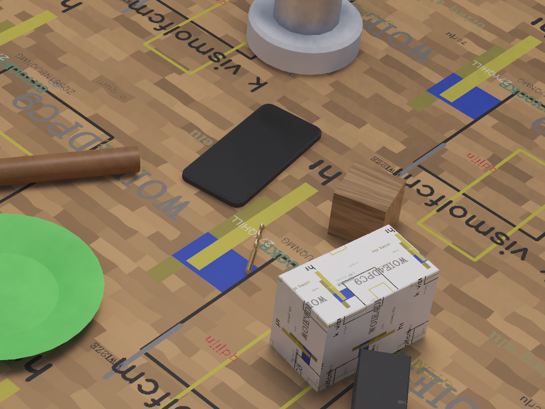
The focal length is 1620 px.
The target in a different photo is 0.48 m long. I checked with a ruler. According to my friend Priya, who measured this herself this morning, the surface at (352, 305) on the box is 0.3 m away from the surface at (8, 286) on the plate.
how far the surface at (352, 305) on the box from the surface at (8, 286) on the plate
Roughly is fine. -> The surface at (352, 305) on the box and the surface at (8, 286) on the plate are 0.3 m apart.
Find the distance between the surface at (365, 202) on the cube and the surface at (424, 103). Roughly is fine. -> The Euclidean distance from the surface at (365, 202) on the cube to the surface at (424, 103) measures 0.2 m.
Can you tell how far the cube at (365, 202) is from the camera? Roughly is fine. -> The camera depth at the cube at (365, 202) is 1.4 m.
